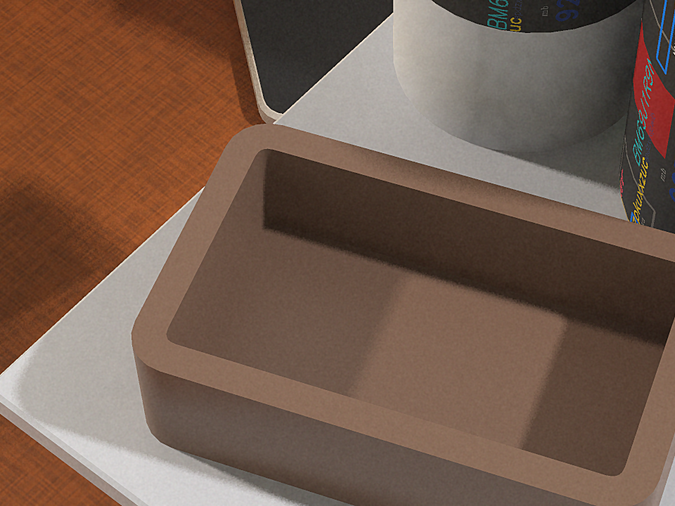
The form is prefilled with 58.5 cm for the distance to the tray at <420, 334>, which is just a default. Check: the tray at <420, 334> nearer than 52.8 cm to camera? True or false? true
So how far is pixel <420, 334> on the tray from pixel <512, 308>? 2.1 cm or so.
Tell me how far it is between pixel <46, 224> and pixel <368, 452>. 31.1 cm or so.
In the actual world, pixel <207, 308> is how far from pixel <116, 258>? Roughly 25.3 cm in a straight line.
